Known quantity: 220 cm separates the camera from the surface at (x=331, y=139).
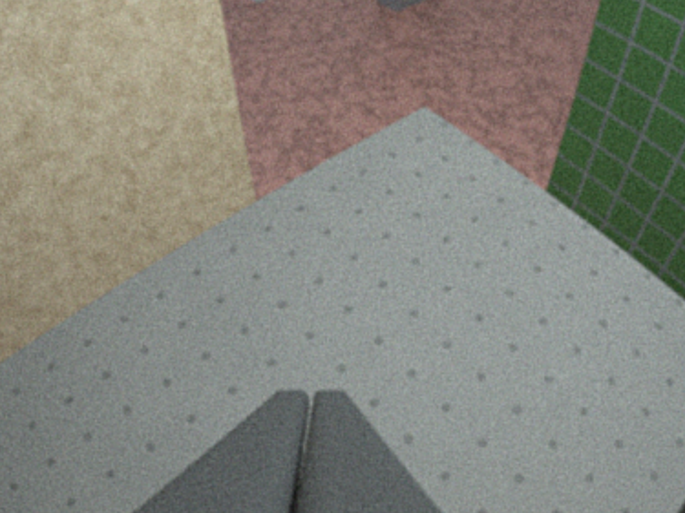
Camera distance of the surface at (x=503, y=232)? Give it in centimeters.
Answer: 35 cm.
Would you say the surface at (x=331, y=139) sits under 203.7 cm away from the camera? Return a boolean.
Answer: False
